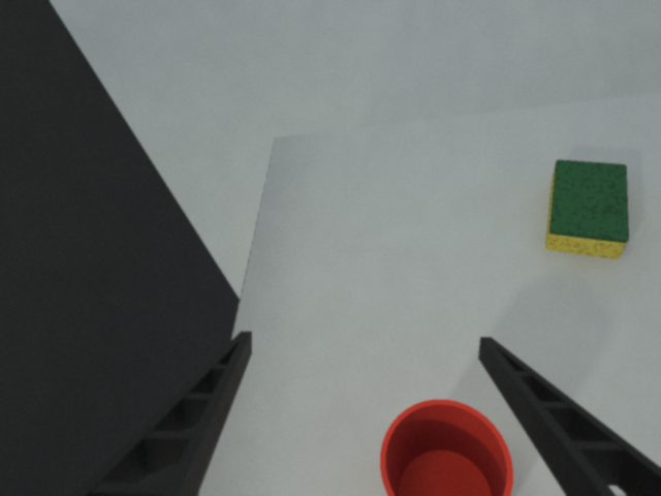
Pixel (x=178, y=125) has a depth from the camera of 190.6 cm.
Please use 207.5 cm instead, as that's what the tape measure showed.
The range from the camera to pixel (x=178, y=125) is 207.5 cm.
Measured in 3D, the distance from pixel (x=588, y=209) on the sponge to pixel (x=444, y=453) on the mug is 25.8 cm.
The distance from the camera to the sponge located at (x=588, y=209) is 43.4 cm.
